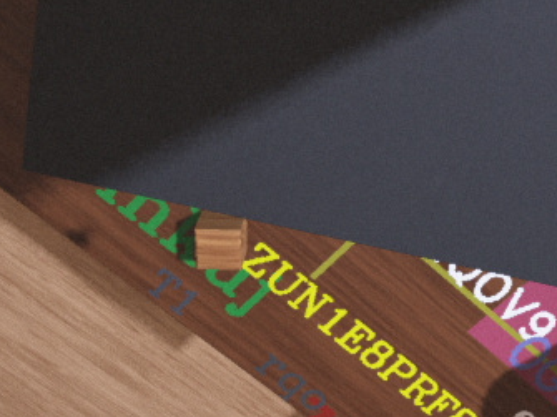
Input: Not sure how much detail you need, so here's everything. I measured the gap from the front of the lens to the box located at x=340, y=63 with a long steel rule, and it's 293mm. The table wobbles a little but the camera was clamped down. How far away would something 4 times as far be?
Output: 1172mm
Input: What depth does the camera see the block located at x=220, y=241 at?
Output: 358mm
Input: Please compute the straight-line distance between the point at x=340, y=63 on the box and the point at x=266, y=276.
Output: 135mm
